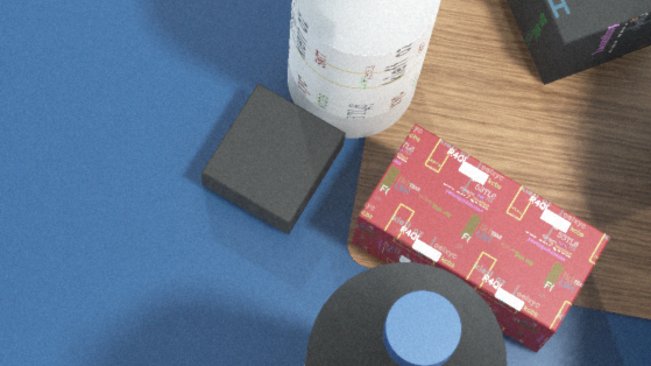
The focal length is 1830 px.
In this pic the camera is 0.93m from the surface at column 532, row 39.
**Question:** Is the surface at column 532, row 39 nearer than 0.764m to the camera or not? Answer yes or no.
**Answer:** no

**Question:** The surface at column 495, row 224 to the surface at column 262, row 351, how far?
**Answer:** 0.134m

